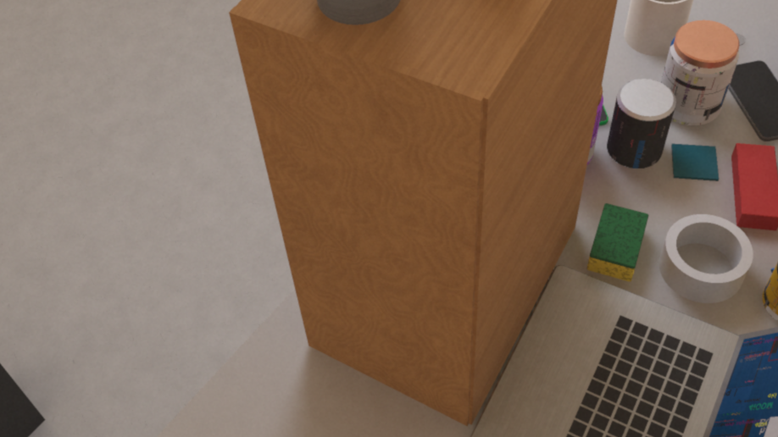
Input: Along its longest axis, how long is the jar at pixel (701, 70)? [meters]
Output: 0.15 m
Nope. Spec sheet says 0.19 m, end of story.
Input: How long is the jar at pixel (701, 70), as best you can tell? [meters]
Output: 0.19 m
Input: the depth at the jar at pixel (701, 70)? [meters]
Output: 1.64 m
